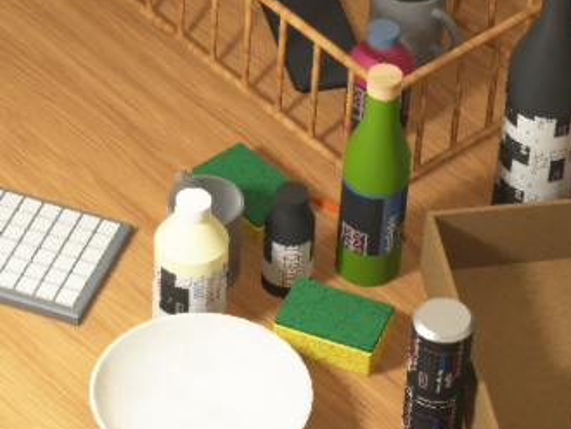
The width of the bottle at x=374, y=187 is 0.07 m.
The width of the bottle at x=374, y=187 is 0.07 m.
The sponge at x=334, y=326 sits 3.53 m from the camera.
